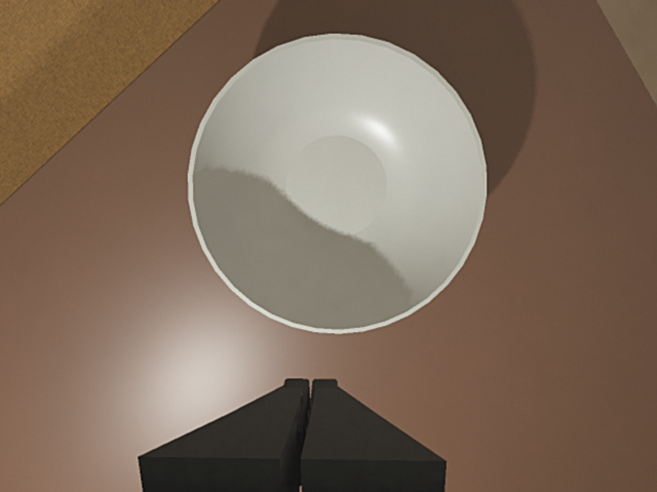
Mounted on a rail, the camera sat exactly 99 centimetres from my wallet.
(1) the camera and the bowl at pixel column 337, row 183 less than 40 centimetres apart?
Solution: yes
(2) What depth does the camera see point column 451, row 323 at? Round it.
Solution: 35 centimetres
